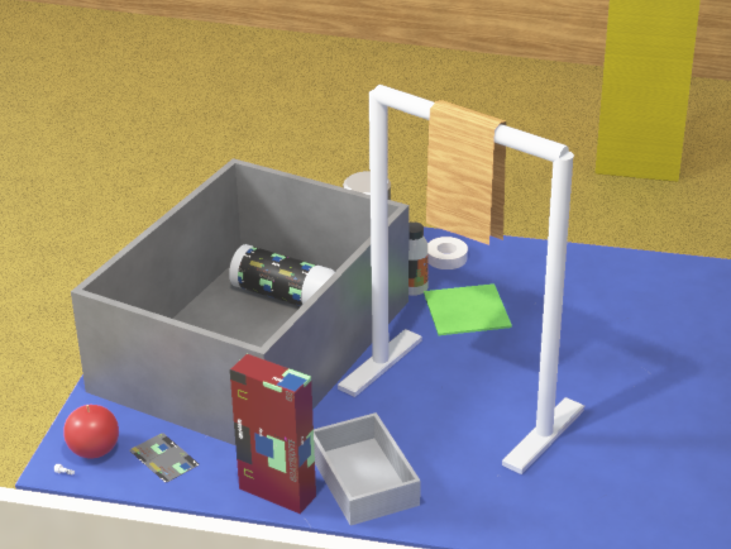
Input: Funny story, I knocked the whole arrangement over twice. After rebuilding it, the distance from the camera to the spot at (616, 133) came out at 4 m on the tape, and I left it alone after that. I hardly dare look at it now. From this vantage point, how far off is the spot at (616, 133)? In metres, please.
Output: 4 m
